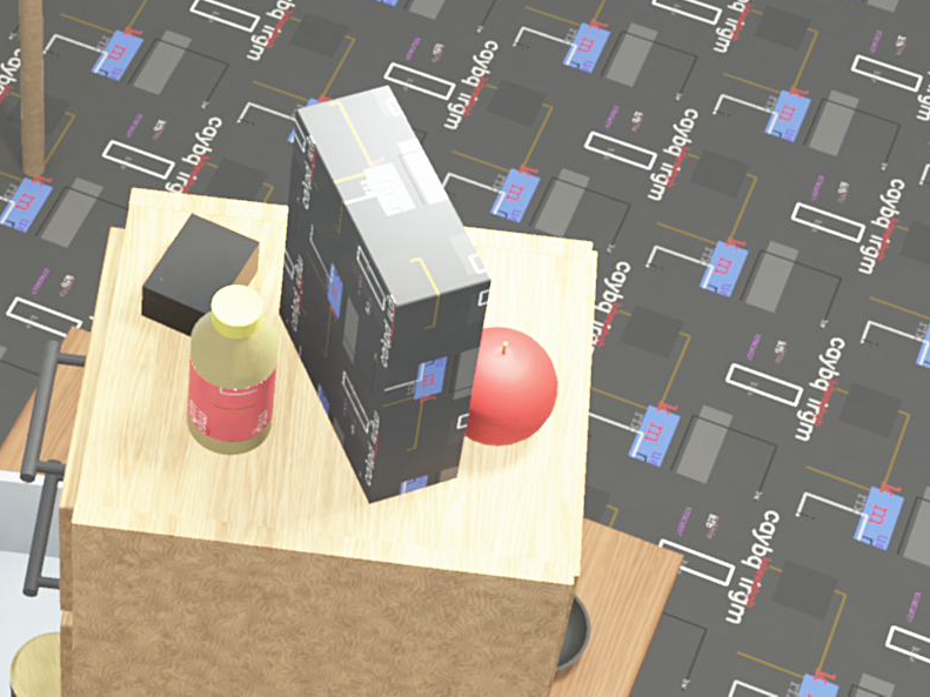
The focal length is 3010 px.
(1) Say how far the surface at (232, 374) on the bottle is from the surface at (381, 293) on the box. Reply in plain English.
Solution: Taking depth into account, the surface at (232, 374) on the bottle and the surface at (381, 293) on the box are 14 centimetres apart.
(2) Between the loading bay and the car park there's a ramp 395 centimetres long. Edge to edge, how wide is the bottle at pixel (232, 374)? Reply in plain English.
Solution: The bottle at pixel (232, 374) measures 5 centimetres across.
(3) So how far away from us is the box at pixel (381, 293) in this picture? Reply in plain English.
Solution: Seen from the camera, the box at pixel (381, 293) lies at a depth of 172 centimetres.
